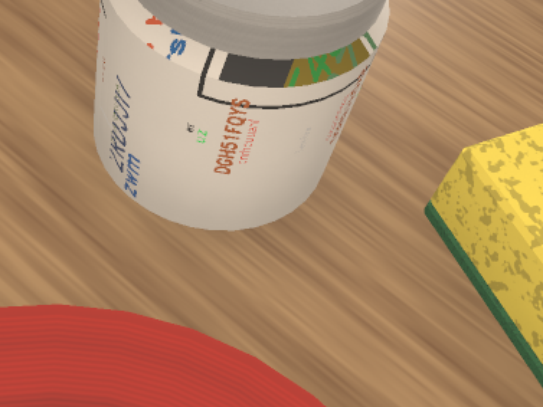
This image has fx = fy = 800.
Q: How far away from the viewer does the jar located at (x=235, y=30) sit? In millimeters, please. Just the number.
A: 195
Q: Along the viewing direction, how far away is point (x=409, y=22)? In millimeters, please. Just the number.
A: 352
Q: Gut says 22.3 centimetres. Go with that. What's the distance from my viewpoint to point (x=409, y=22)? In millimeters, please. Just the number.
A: 352
